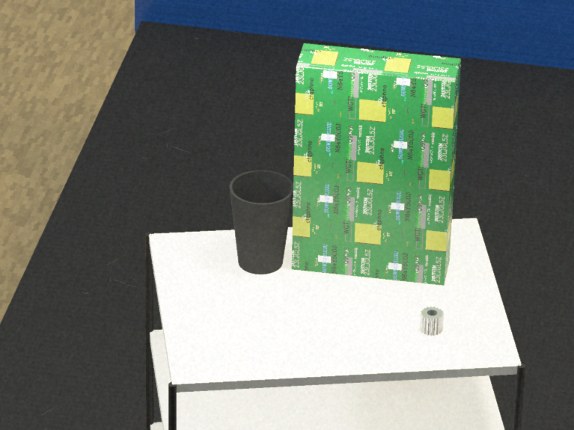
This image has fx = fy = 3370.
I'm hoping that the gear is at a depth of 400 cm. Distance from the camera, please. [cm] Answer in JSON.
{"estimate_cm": 388}
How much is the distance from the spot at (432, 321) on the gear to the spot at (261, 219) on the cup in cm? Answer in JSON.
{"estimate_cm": 24}
